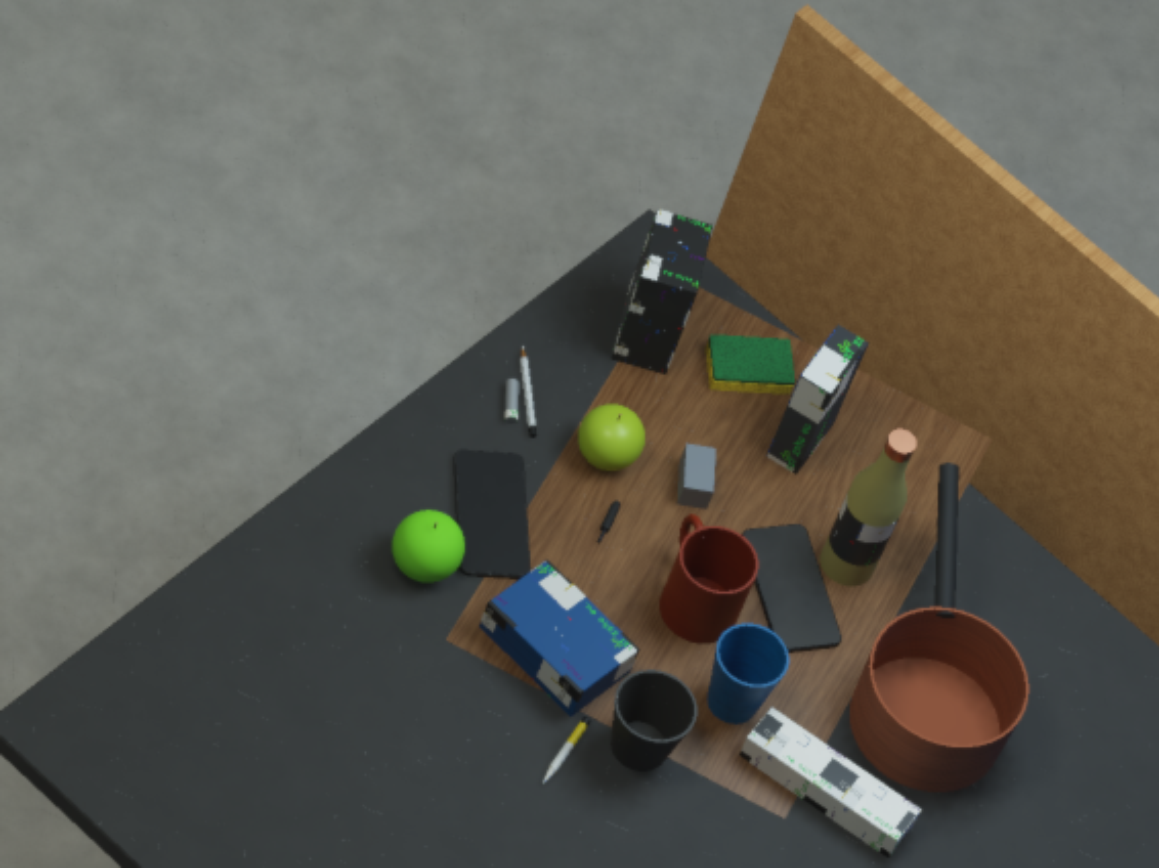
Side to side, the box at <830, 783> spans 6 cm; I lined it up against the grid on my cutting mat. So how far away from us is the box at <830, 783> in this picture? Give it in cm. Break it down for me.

Physical span = 6.0 cm (given)
Opposite edges: (814, 804), (845, 759)
Apparent span = √((845 − 814)² + (804 − 759)²) = 55 px
Focal length ≈ 5090 px
Distance = focal length × physical span / apparent span = 5090 × 6.0 / 55 = 555.3 cm
